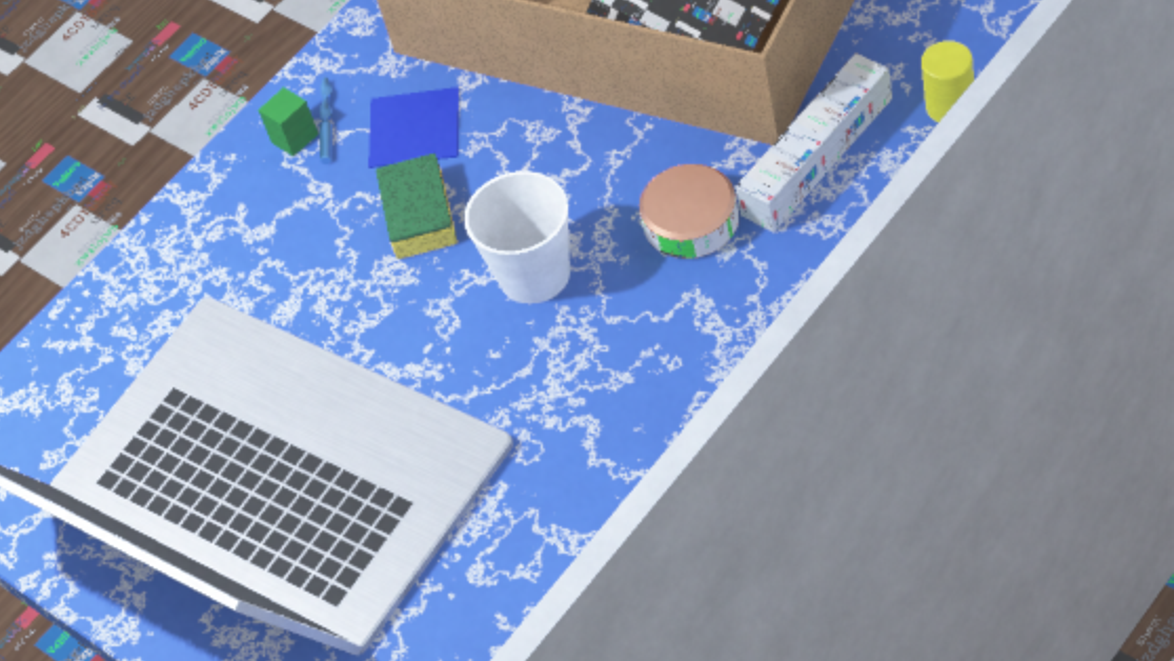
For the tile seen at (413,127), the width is 0.3 feet.
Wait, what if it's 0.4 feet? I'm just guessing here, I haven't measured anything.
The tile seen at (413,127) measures 0.3 feet across.
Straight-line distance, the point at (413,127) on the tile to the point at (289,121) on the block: 0.4 feet.
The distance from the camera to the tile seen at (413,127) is 8.1 feet.
